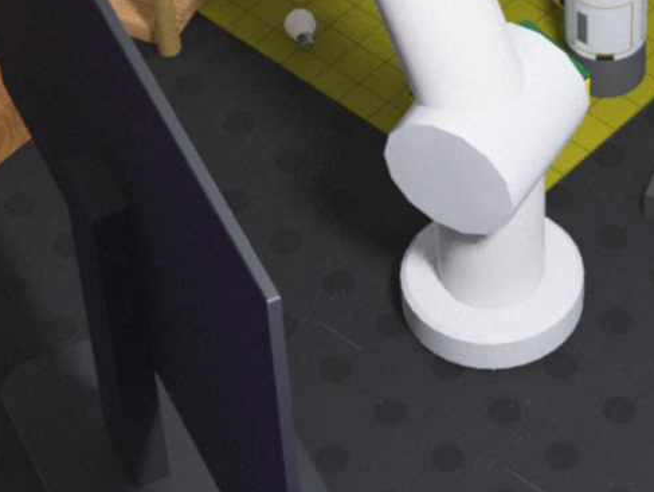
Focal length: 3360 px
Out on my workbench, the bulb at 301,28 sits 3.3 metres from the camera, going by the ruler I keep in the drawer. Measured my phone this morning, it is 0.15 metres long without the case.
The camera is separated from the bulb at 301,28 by 3.3 metres.
